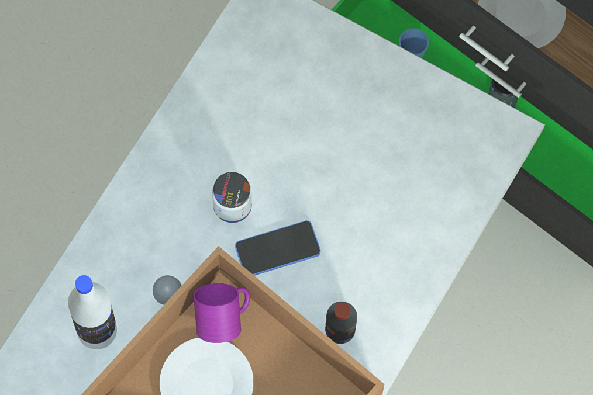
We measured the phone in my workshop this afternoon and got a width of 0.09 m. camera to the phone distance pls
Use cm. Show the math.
True span = 9.0 cm (your figure)
Edges: (272, 230), (283, 266)
Span in pixels = sqrt((283 - 272)**2 + (266 - 230)**2) = 38 px
Focal length ~ 2090 px
Depth = focal length * true span / span in pixels = 2090 * 9.0 / 38 = 495.0 cm
